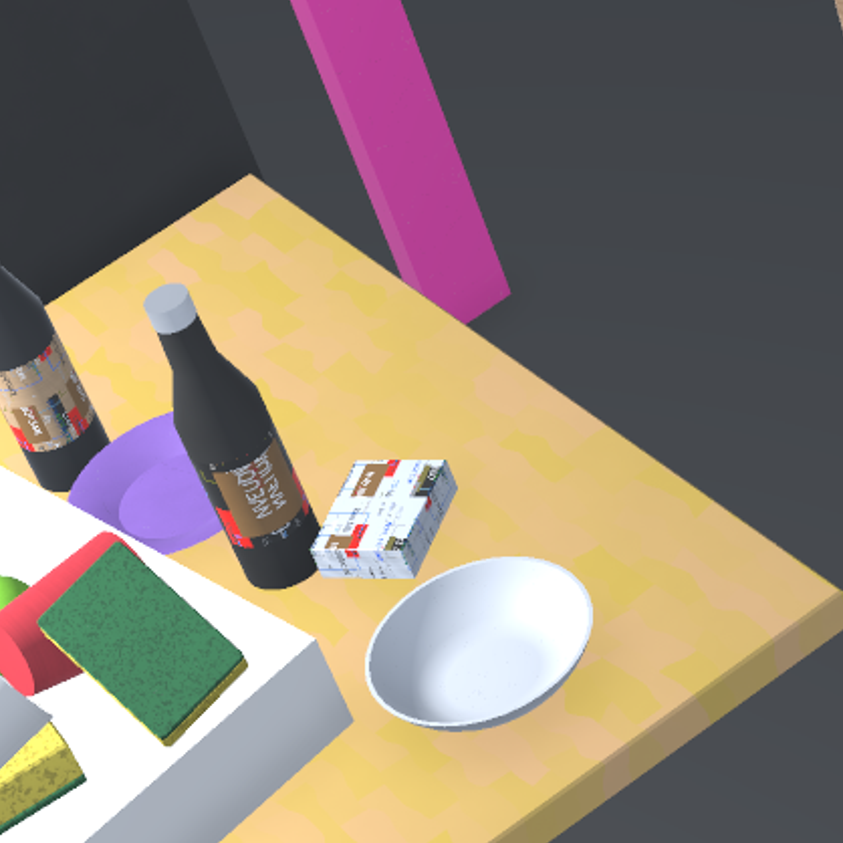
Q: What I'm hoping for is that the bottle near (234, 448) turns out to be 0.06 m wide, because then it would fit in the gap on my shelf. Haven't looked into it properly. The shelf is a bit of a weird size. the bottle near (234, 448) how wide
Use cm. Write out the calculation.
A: Depth ~ 214.8 cm
Endpoints: (187, 454), (270, 416)
Apparent size = sqrt((270 - 187)**2 + (454 - 416)**2) = 91 px
Focal length ~ 3300 px
Actual size = depth * apparent size / focal length = 214.8 * 91 / 3300 = 5.9 cm
